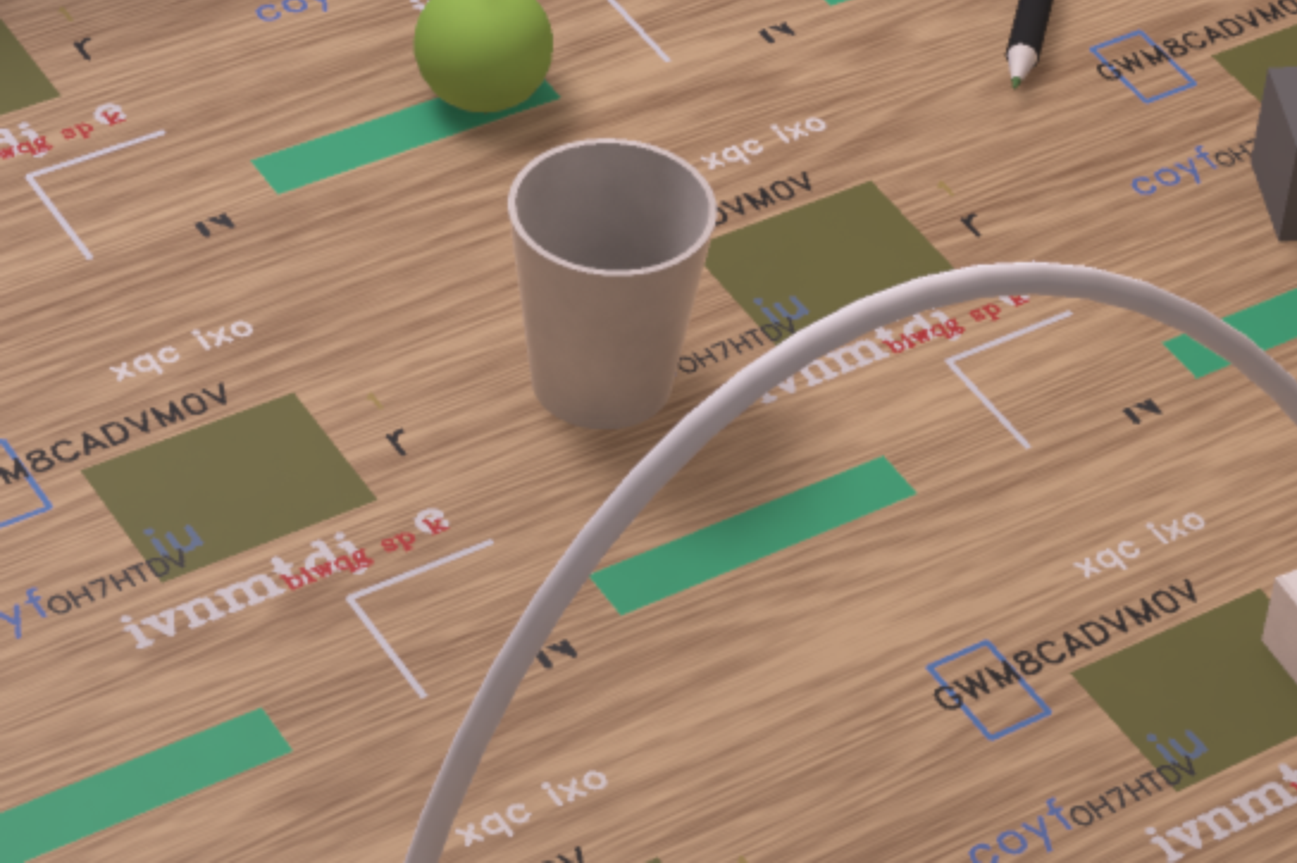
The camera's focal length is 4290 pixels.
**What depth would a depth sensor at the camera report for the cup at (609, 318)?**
177 centimetres

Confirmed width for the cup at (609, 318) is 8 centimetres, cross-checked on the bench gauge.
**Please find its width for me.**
8 centimetres

